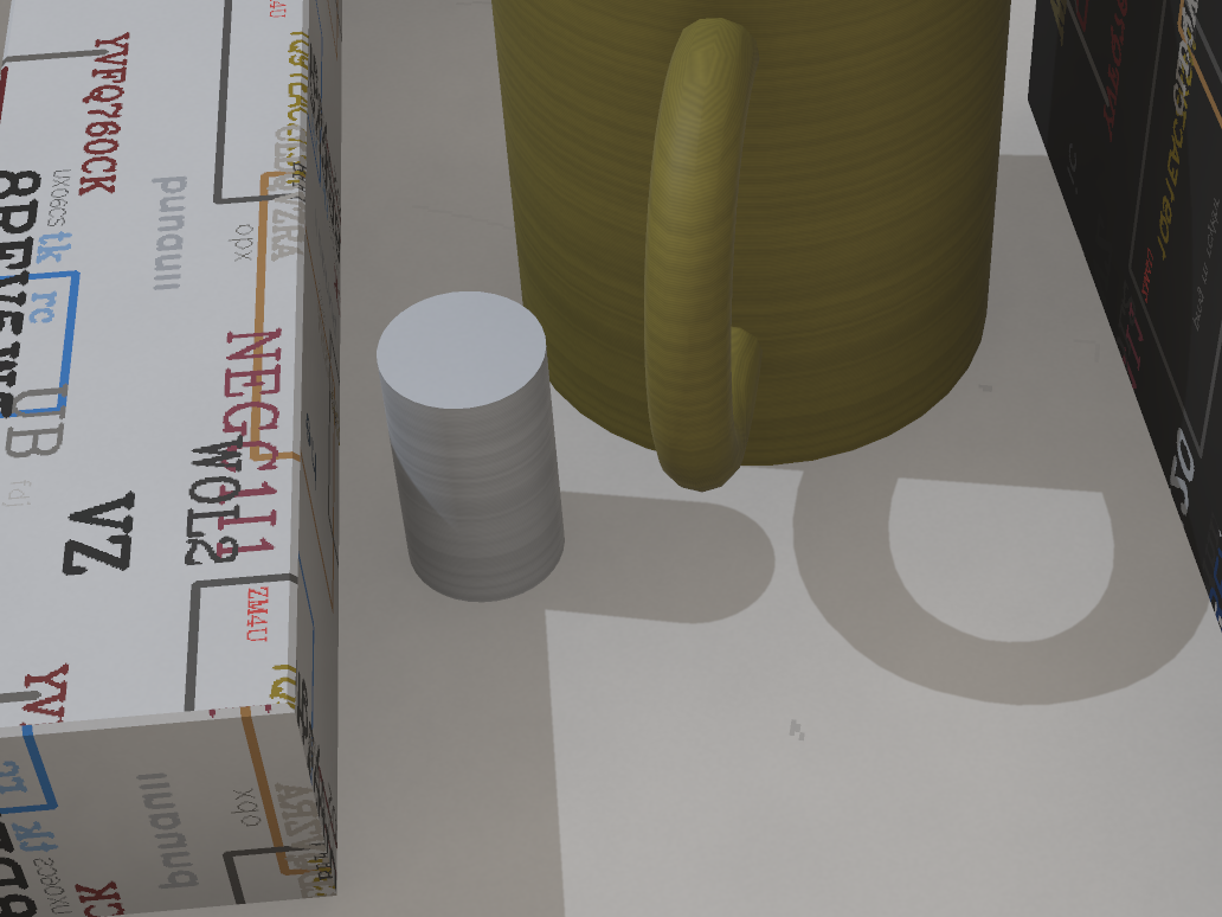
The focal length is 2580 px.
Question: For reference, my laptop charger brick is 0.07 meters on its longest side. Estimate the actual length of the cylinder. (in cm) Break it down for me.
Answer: Depth ~ 33.3 cm
Opposite edges: (455, 293), (486, 601)
Apparent span = sqrt((486 - 455)**2 + (601 - 293)**2) = 310 px
True span = depth * apparent span / focal length = 33.3 * 310 / 2580 = 4.0 cm
